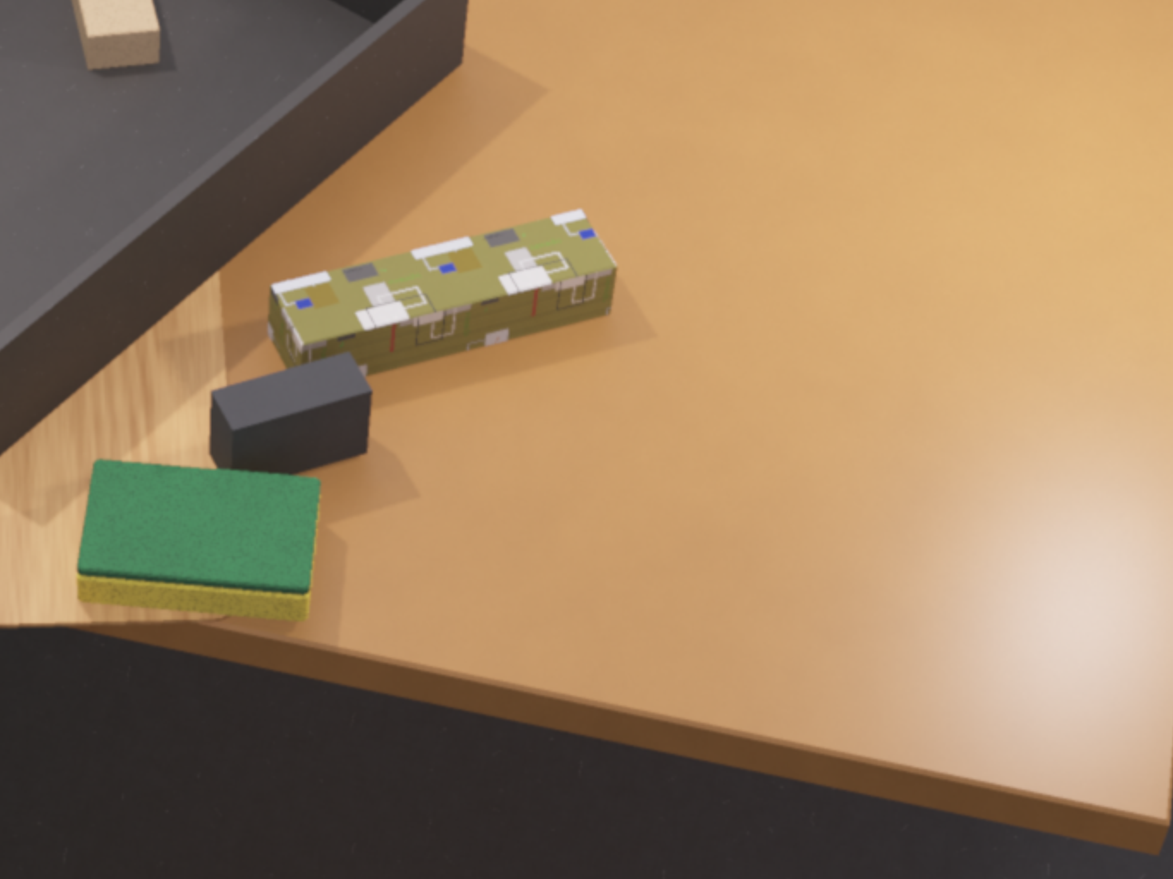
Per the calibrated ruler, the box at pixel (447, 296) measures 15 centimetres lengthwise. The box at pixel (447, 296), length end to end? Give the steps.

Real size = 15.0 cm (your figure)
There's nothing to calculate: the length is 15.0 cm.
